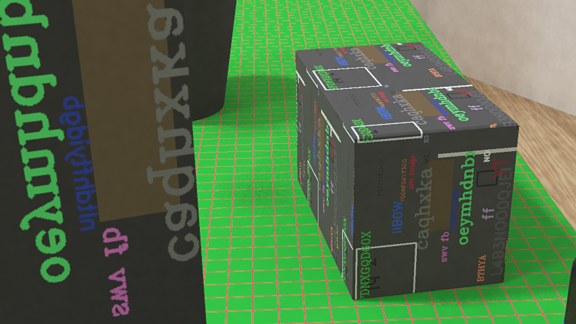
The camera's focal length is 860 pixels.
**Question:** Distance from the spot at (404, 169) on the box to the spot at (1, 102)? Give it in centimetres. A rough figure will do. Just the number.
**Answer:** 20

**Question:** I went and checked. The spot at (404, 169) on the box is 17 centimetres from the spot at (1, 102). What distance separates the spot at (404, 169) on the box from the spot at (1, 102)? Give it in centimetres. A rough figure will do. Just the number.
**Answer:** 17

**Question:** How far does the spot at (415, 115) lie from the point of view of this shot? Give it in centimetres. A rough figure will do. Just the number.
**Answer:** 30

